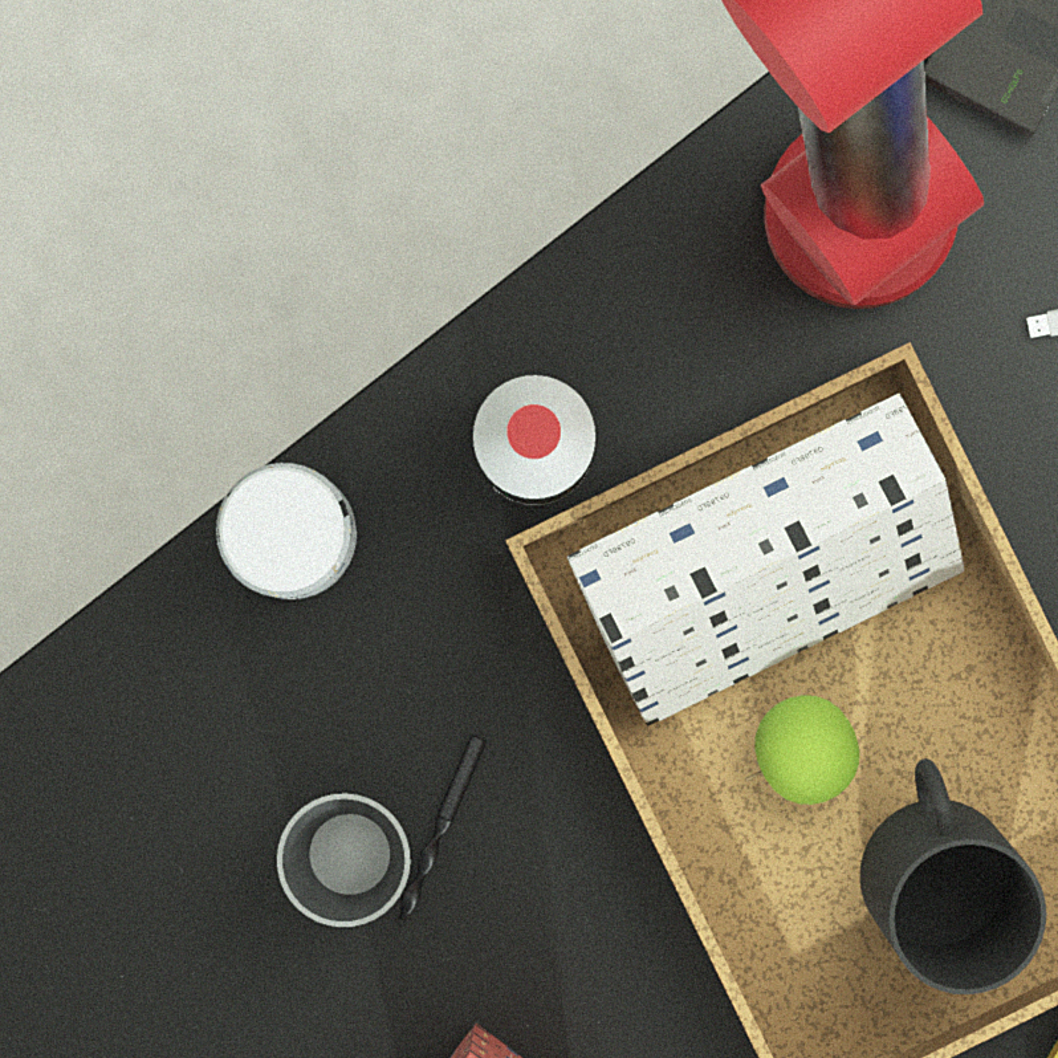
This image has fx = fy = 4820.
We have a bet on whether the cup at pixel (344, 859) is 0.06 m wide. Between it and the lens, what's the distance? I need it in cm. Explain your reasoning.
Actual size: about 7.6 cm
Endpoints: (277, 860), (409, 860)
Size in the image = 409 - 277 = 132 px
Distance = focal length * actual size / size in the image = 4820 * 7.6 / 132 = 277.5 cm
